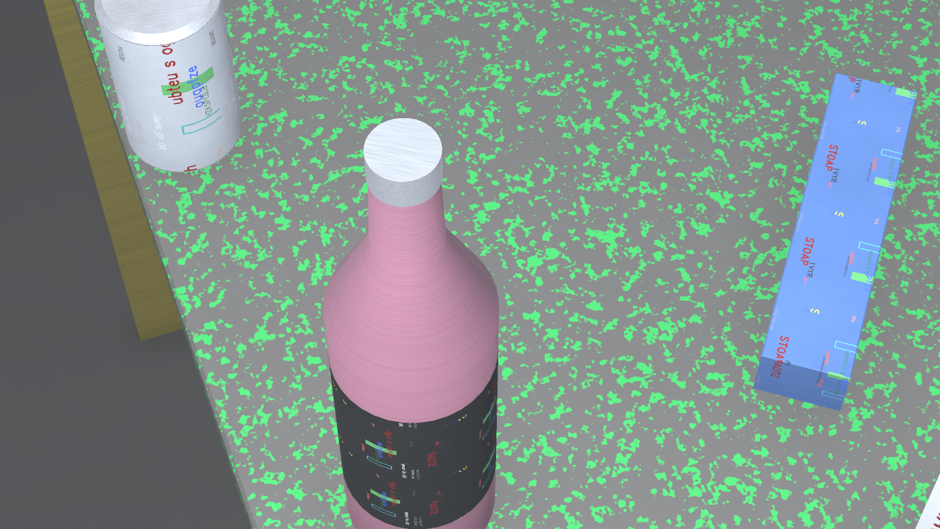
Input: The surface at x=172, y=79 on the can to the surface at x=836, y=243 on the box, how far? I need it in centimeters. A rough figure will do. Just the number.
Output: 36
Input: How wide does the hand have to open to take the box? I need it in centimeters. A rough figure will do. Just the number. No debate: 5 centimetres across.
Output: 5
